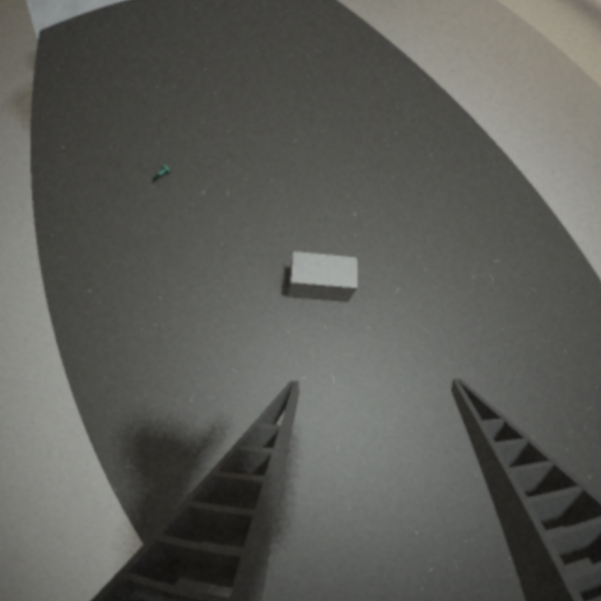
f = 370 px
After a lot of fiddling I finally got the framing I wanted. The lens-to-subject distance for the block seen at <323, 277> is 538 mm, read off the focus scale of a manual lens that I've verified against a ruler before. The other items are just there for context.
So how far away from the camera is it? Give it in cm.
53.8

